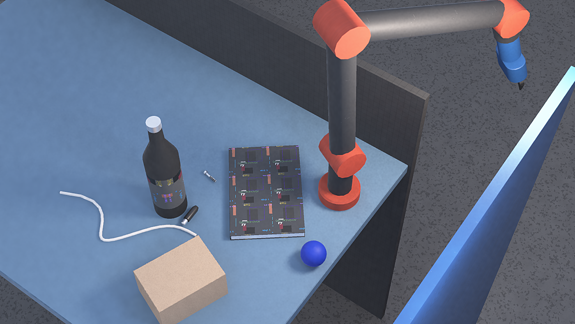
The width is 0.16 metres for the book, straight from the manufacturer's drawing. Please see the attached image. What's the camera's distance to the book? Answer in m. 1.84
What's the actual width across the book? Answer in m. 0.16
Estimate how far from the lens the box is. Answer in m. 1.63
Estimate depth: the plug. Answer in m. 1.81
